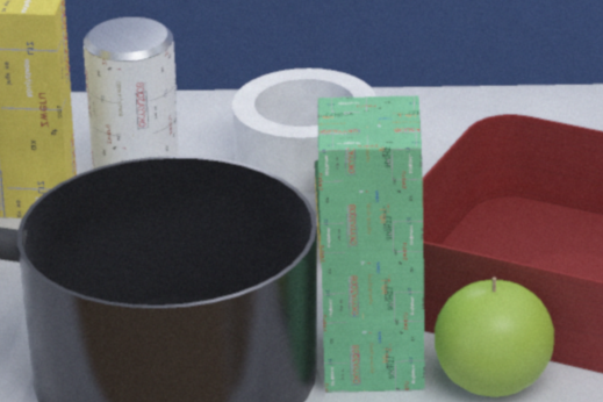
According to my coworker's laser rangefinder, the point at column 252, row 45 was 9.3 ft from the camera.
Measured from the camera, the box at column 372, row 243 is 7.1 ft away.
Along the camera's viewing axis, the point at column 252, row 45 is 9.3 ft out.
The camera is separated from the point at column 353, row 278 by 7.1 ft.
